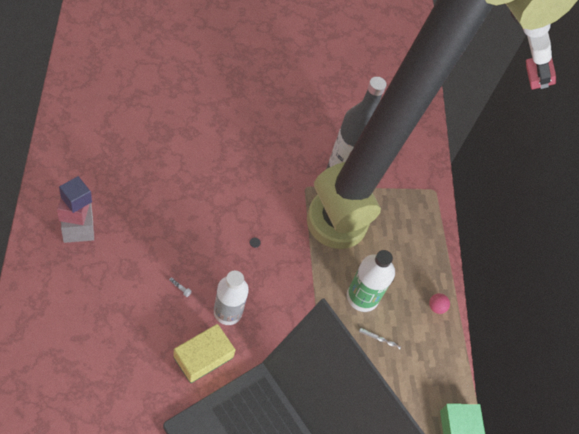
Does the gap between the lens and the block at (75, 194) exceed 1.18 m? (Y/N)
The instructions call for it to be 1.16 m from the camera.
Y
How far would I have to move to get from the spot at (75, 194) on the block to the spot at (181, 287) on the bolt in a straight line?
0.26 m
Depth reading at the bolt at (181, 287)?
1.49 m
